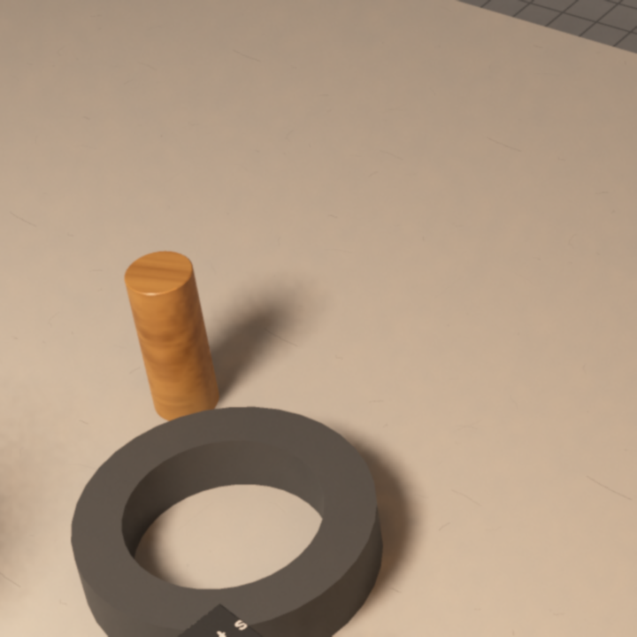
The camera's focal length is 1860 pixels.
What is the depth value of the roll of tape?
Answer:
approximately 0.724 m
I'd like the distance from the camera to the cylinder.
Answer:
approximately 0.734 m
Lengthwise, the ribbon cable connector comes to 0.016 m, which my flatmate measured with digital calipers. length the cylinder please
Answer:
approximately 0.07 m
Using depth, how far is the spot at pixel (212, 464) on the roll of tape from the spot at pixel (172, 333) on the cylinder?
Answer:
approximately 0.054 m
